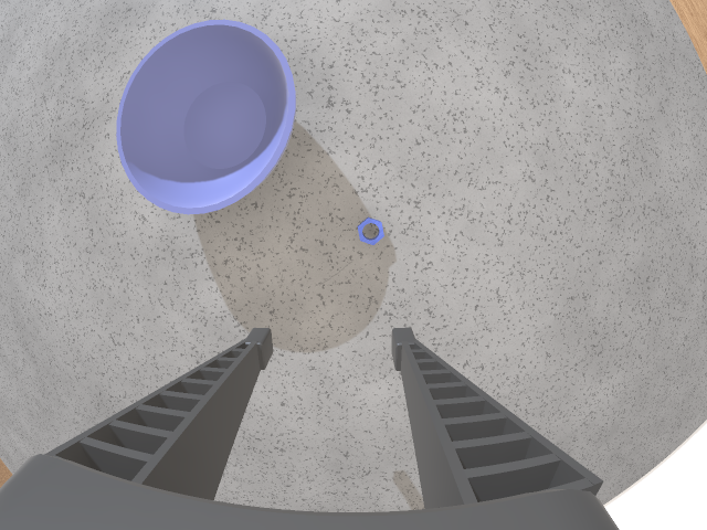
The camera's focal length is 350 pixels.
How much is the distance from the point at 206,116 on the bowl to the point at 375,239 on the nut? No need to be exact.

12 centimetres.

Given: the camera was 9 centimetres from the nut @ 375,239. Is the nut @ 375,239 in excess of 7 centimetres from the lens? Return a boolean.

True

